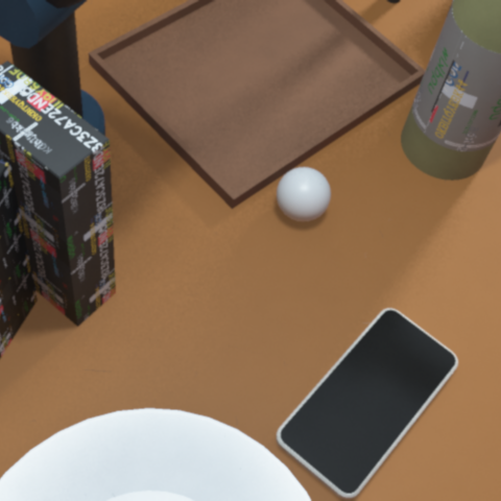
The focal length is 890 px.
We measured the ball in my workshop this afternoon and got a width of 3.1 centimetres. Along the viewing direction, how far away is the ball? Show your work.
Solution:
True size ≈ 3.1 cm (given)
Edge pixels: (277, 194), (330, 194)
Apparent size = 330 − 277 = 53 px
Distance from the camera = focal length × true size ÷ apparent size = 890 × 3.1 ÷ 53 = 52.1 cm
